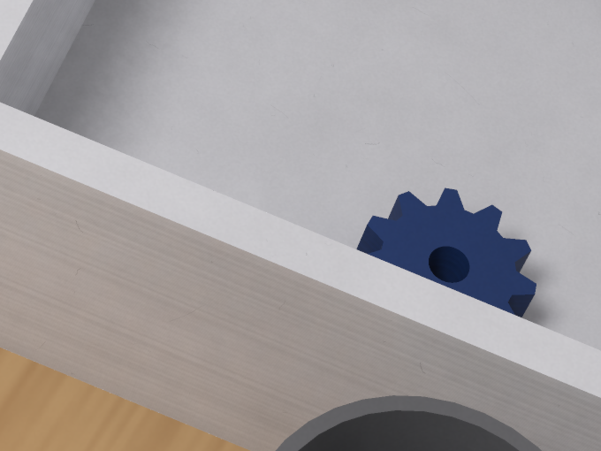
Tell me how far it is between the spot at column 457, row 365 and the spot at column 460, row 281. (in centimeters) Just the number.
6.1

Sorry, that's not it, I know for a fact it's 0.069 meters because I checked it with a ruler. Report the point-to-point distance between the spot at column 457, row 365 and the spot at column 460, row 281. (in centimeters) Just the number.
6.9

